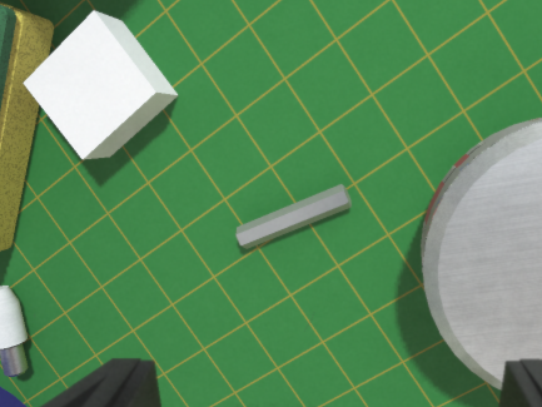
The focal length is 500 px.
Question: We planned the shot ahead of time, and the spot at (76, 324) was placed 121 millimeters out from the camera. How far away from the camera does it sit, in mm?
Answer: 121 millimeters

